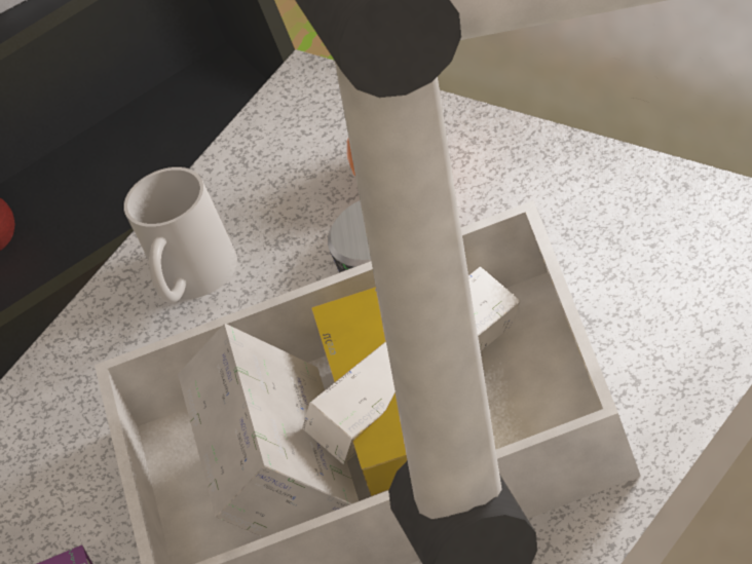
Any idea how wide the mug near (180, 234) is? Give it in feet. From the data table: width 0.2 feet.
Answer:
0.2
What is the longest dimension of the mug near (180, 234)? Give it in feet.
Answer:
0.3
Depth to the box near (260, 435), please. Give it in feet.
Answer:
7.3
